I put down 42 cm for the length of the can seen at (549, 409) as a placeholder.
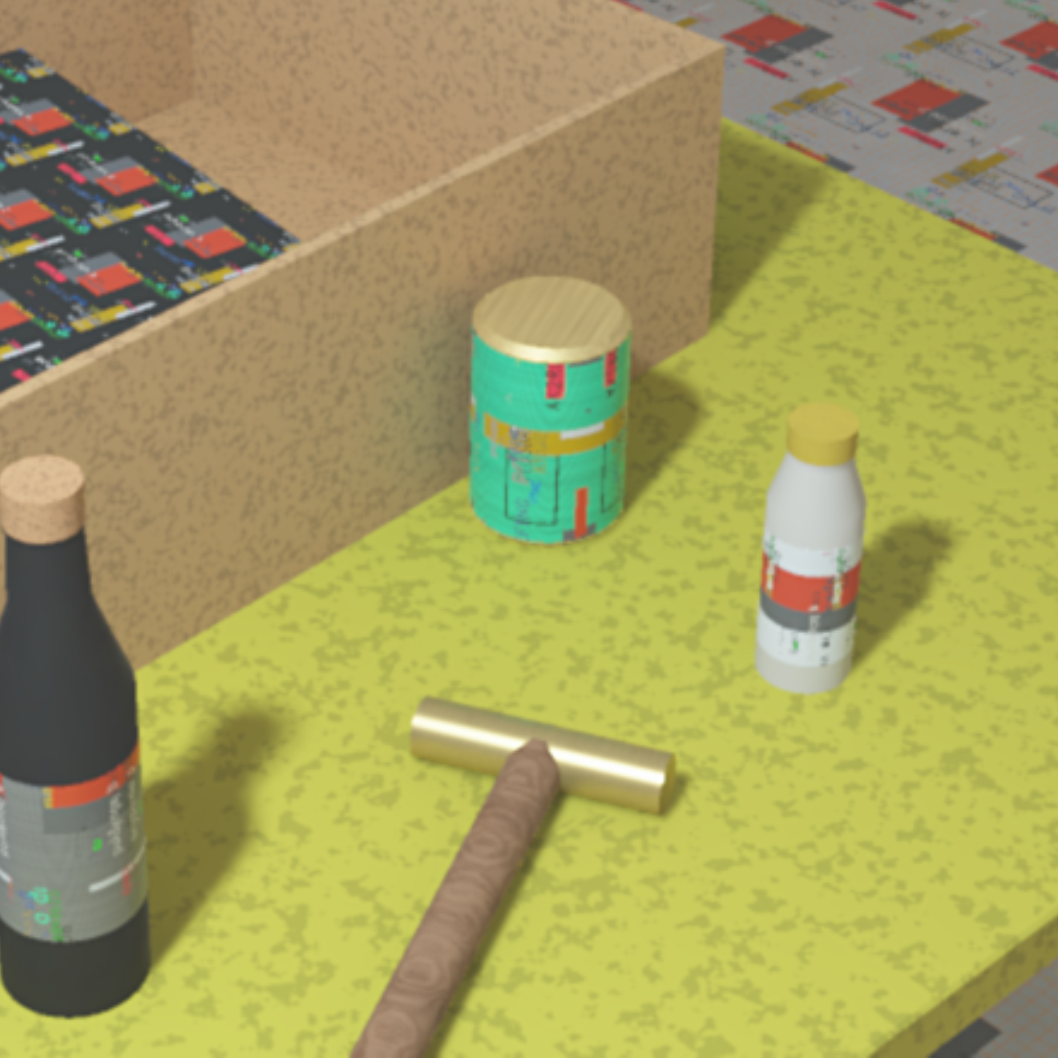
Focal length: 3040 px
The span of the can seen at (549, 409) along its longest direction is 13 cm.
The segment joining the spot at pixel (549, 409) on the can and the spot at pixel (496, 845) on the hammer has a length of 24 cm.
